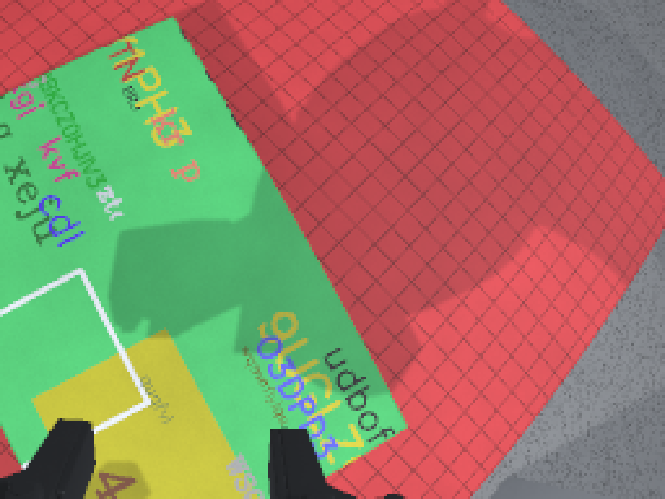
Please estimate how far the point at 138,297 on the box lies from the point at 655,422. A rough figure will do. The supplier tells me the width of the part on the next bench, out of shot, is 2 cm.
Approximately 114 cm

